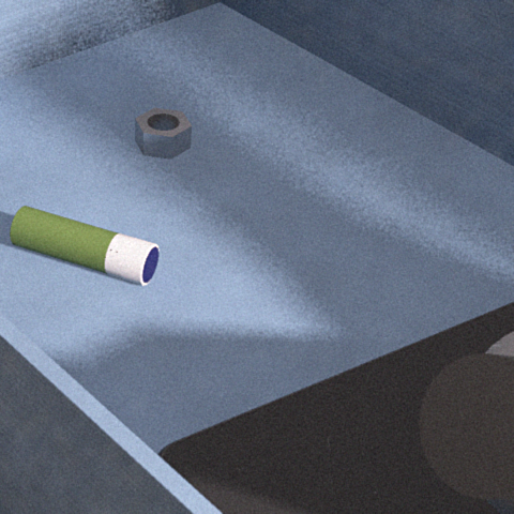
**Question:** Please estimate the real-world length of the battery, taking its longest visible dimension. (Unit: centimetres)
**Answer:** 5.1 cm

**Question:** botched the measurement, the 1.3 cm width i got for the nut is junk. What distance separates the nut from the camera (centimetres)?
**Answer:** 50.8 cm

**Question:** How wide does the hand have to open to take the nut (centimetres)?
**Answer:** 2.1 cm

